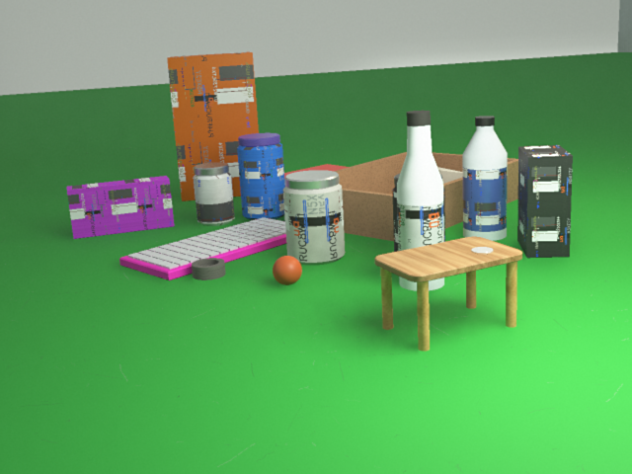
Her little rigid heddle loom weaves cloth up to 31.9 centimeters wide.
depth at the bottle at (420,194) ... 99.5 centimeters
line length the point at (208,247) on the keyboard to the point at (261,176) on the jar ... 24.1 centimeters
